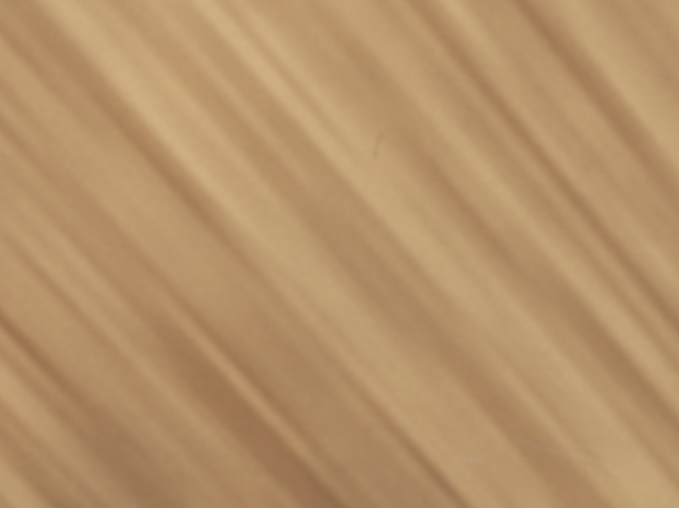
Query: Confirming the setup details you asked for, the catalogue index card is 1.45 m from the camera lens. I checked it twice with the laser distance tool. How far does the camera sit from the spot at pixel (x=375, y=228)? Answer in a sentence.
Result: In camera coordinates, the spot at pixel (x=375, y=228) has a depth of 0.212 m.
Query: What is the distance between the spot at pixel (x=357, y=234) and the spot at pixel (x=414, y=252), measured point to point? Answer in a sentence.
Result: From the spot at pixel (x=357, y=234) to the spot at pixel (x=414, y=252) it is 0.01 m.
